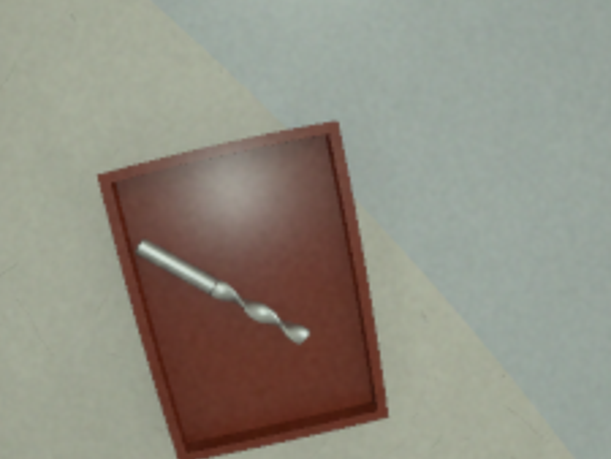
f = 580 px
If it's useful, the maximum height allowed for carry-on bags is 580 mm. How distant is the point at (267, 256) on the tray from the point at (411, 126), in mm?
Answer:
83
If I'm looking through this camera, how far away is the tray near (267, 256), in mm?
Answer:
239
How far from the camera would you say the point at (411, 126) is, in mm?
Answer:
245
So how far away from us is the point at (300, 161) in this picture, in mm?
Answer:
236
